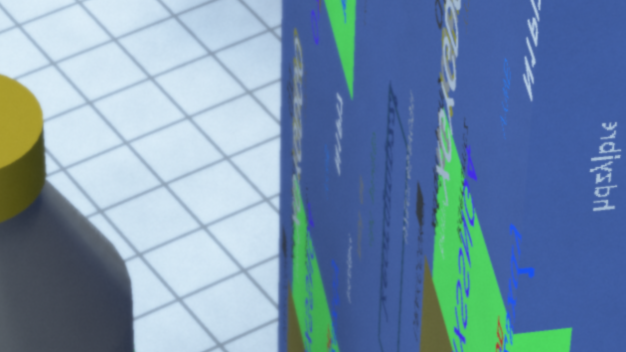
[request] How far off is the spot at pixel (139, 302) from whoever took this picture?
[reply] approx. 0.74 m
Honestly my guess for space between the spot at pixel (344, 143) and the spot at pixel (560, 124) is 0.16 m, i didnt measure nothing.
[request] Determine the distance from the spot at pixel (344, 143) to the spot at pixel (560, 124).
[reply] approx. 0.167 m
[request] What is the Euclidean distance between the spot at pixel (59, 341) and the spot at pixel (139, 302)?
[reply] approx. 0.167 m
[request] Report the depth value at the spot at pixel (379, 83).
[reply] approx. 0.517 m
